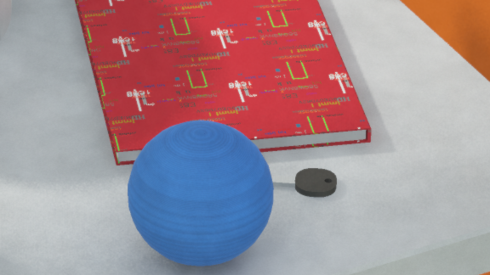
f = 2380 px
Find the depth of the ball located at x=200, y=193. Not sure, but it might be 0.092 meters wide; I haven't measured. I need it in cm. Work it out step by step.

Real size ~ 7.2 cm
Opposite edges: (128, 193), (273, 193)
Size in pixels = 273 - 128 = 145 px
Distance = focal length * real size / size in pixels = 2380 * 7.2 / 145 = 118.2 cm
